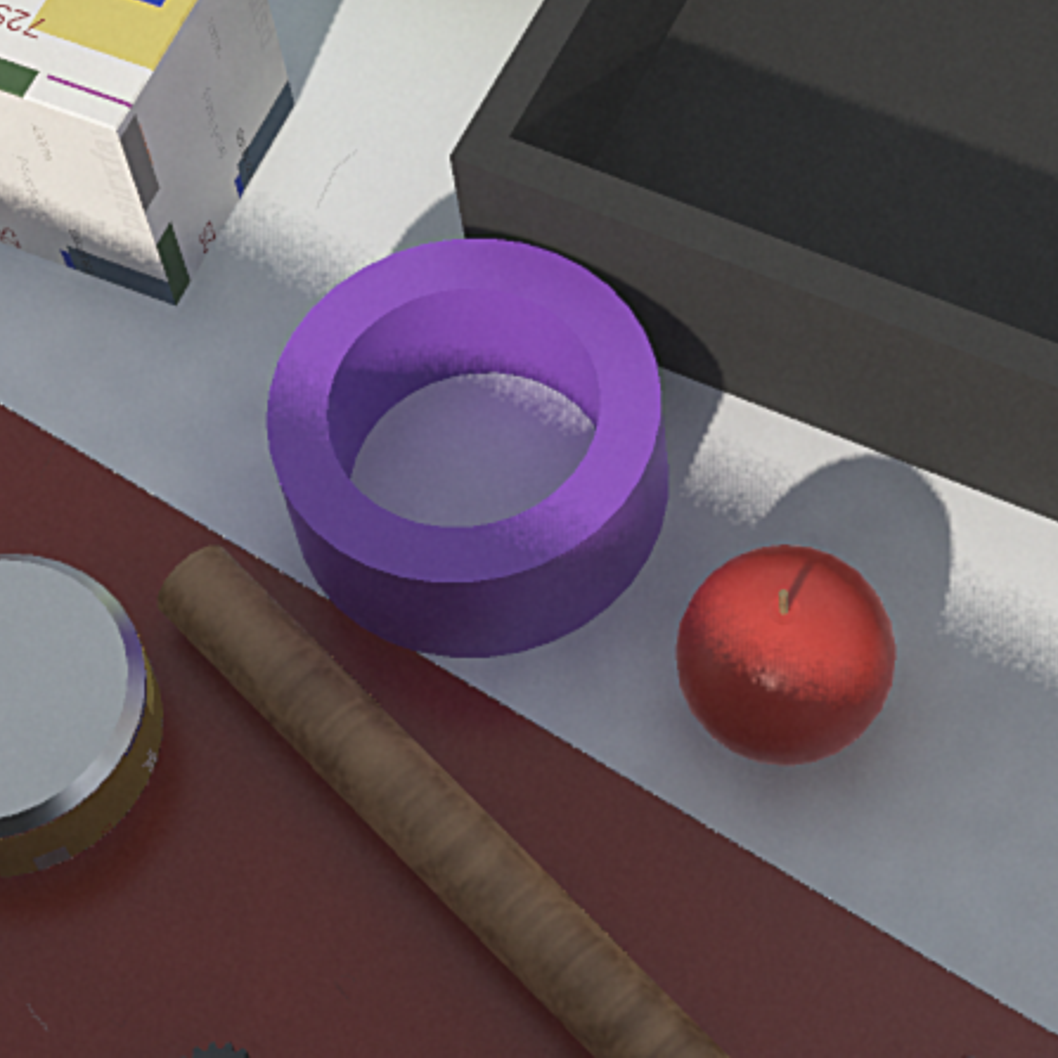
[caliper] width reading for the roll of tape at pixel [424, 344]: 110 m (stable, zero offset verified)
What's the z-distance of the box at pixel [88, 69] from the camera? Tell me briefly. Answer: Its depth is about 901 mm.
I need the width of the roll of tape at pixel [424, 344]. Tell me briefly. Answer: About 107 mm, going by the photo. Is 110 m a typo?
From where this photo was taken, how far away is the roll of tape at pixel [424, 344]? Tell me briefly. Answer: Roughly 938 mm from the viewpoint.
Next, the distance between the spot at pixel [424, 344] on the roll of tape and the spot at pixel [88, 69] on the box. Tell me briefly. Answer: That's roughly 123 mm.
